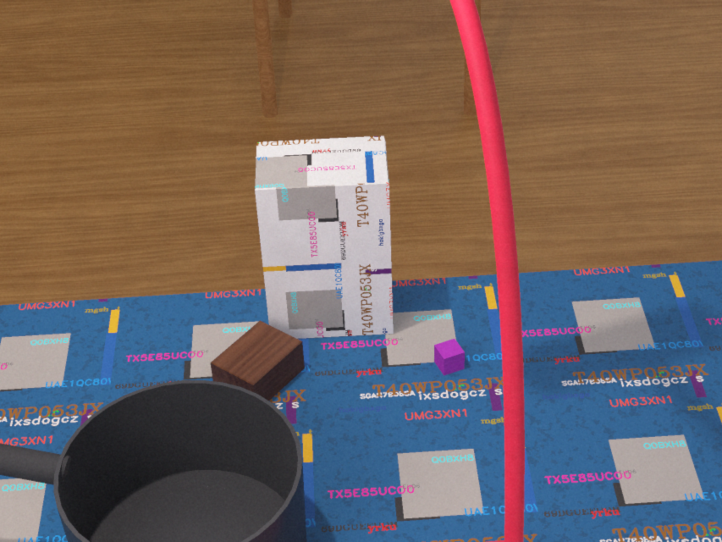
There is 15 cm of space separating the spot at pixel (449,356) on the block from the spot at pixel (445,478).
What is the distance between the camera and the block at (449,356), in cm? 144
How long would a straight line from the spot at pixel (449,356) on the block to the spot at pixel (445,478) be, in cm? 15
